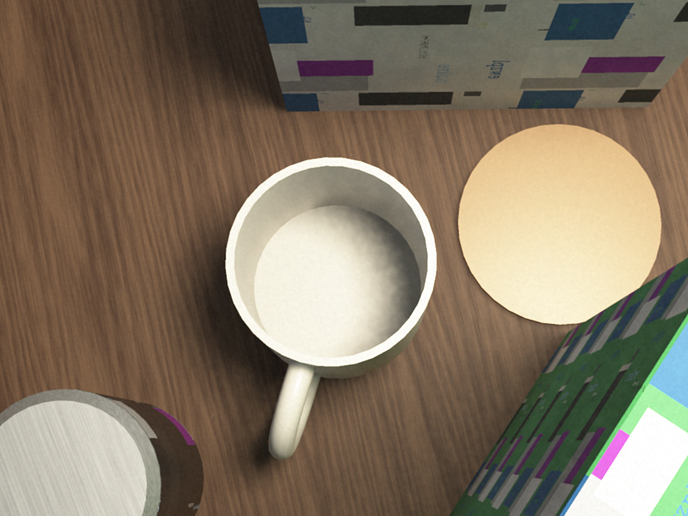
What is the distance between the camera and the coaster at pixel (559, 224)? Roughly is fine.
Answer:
around 58cm
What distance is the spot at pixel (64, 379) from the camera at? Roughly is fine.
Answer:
around 58cm
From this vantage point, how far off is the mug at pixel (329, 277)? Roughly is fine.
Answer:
around 58cm
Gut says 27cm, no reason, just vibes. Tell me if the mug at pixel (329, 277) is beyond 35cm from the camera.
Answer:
yes
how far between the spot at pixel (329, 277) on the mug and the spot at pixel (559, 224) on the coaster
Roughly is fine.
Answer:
around 10cm
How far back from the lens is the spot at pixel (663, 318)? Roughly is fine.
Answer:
around 32cm
